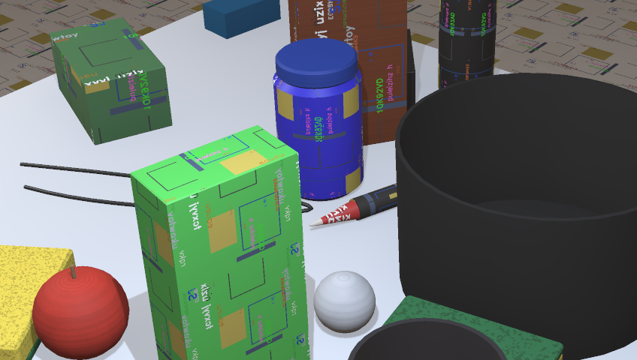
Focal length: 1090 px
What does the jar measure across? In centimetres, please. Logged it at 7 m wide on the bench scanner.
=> I think there's been a mix-up: it looks like 7 centimetres, not 7 m.
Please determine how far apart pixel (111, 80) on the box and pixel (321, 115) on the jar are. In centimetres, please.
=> about 22 centimetres
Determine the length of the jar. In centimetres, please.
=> about 13 centimetres
